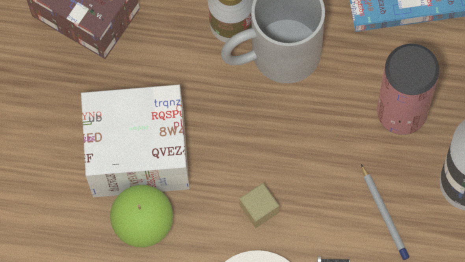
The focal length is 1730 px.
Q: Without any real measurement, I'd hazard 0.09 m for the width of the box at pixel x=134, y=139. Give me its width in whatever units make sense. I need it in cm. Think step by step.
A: Depth ≈ 170.7 cm
Endpoints: (83, 145), (185, 136)
Size in pixels = √((185 - 83)² + (145 - 136)²) = 102 px
Real size = depth · size in pixels / focal length = 170.7 · 102 / 1730 = 10.1 cm
